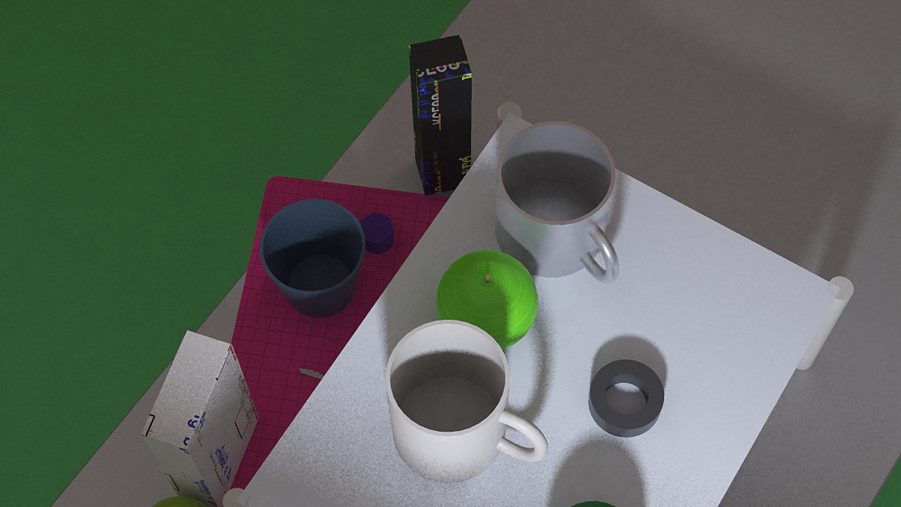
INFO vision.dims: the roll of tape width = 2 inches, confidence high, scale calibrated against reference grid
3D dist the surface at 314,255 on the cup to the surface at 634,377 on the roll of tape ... 13 inches
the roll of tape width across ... 2 inches
